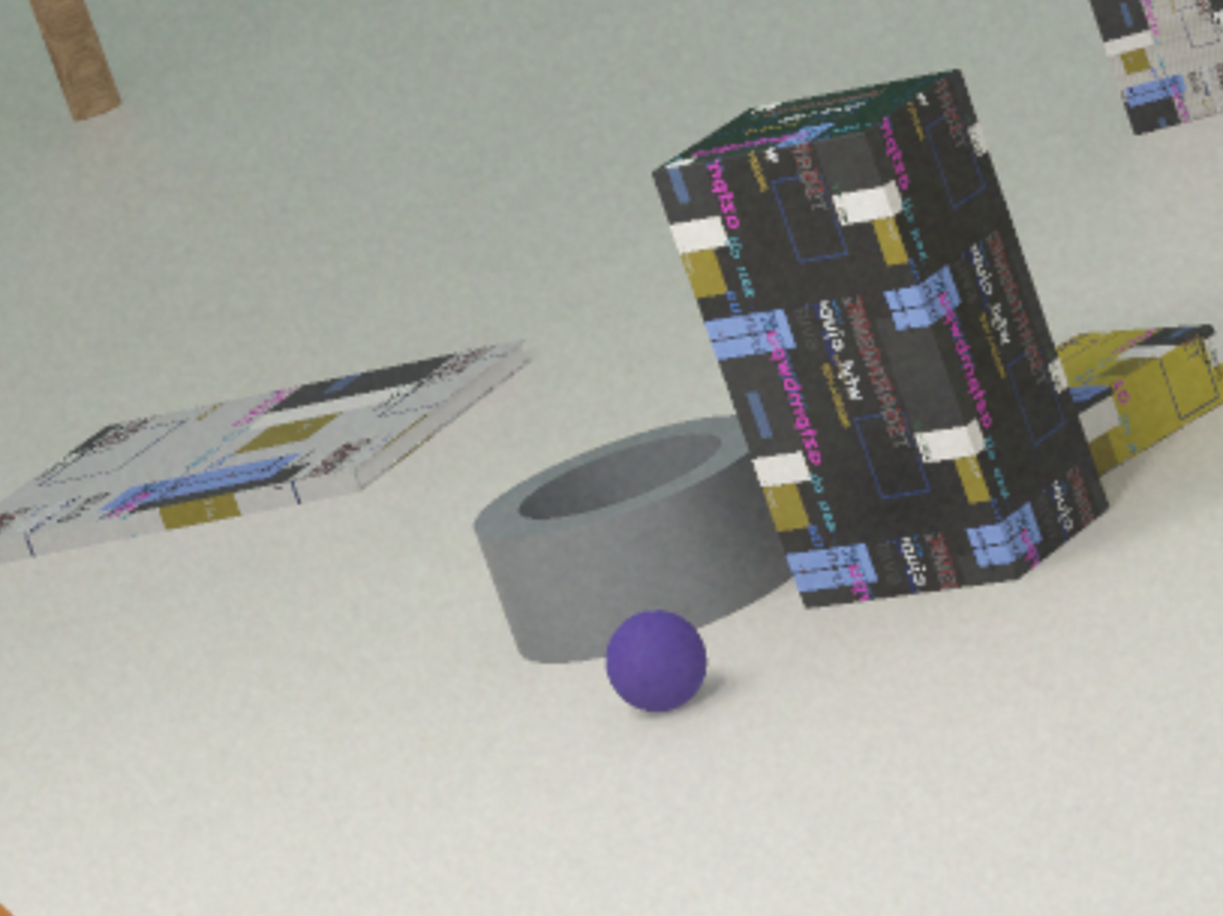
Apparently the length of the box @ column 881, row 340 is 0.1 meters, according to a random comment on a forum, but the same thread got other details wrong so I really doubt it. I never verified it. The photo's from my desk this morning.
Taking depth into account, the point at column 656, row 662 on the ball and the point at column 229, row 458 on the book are 0.6 meters apart.
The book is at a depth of 3.1 meters.
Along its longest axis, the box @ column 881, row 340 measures 0.2 meters.
